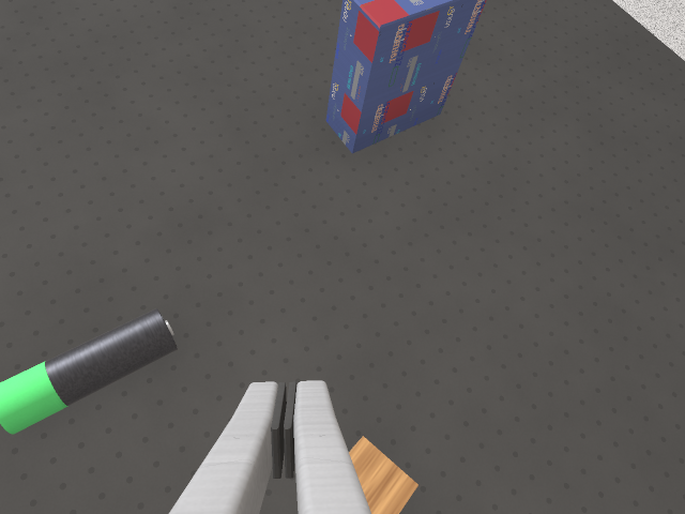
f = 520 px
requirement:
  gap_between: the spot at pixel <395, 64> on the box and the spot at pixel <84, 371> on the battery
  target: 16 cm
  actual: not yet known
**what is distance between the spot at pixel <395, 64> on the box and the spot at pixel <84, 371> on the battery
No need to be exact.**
~20 cm

